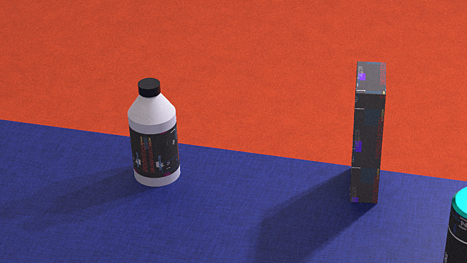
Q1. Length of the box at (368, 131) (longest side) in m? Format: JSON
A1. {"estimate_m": 0.2}

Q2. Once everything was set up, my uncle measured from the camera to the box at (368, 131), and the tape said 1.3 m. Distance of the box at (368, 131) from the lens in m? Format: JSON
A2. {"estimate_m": 1.3}

